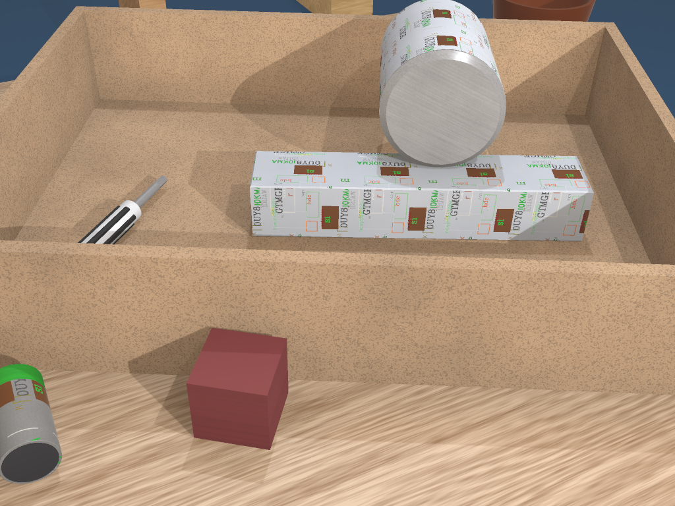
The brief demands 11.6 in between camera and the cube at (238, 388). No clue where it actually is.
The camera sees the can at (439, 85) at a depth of 17.8 in.
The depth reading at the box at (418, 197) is 18.5 in.
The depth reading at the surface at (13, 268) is 14.2 in.
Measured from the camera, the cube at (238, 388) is 13.6 in away.
